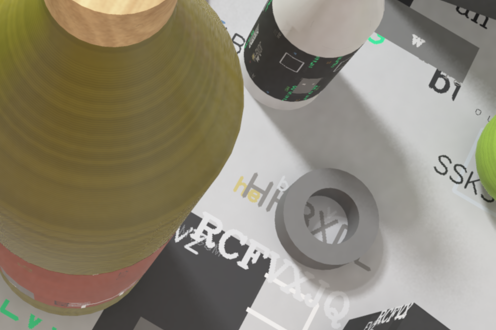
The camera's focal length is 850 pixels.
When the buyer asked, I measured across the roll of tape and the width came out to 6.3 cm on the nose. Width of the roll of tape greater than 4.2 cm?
yes
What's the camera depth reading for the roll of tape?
about 52 cm
